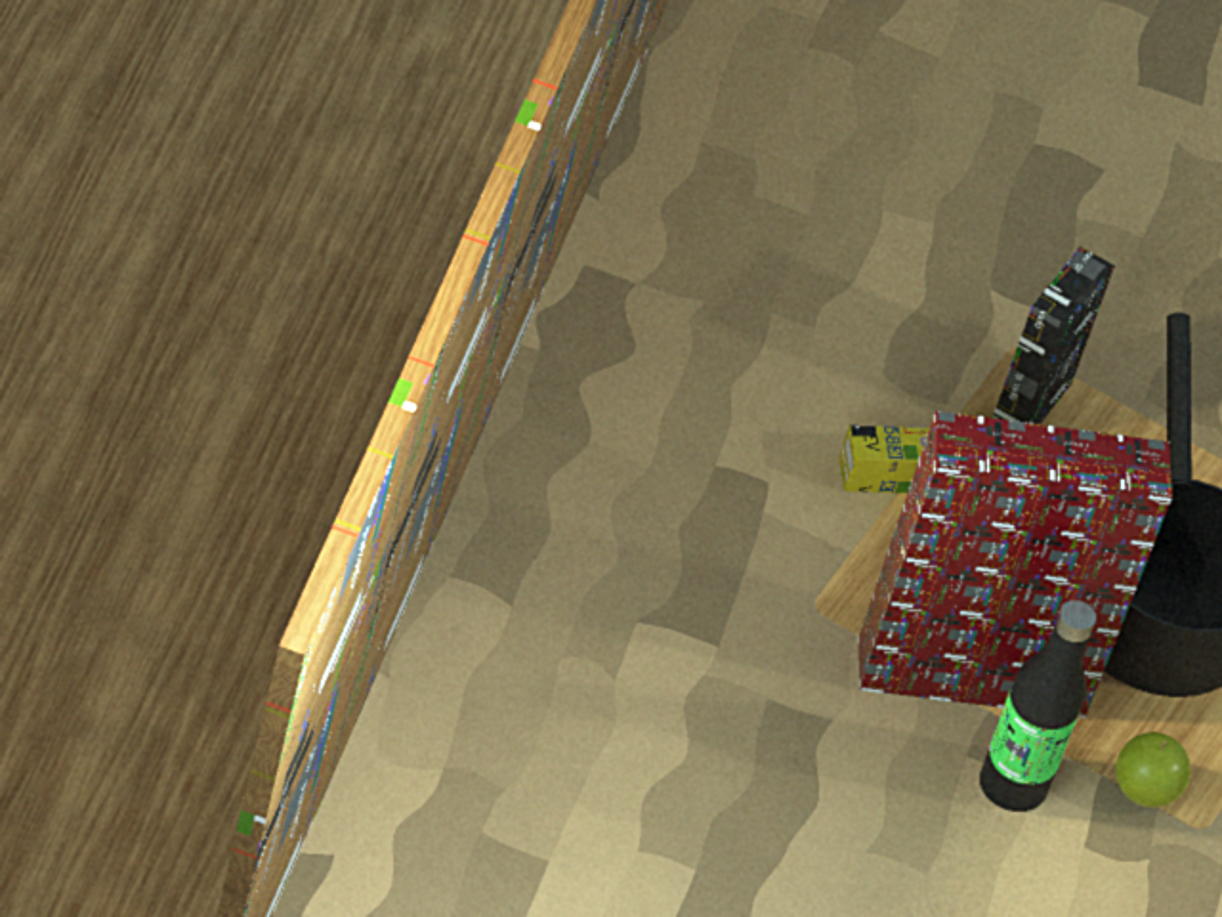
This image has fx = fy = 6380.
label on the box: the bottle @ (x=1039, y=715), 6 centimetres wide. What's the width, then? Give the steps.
Real size ≈ 6.0 cm (given)
There's nothing to calculate: the width is 6.0 cm.
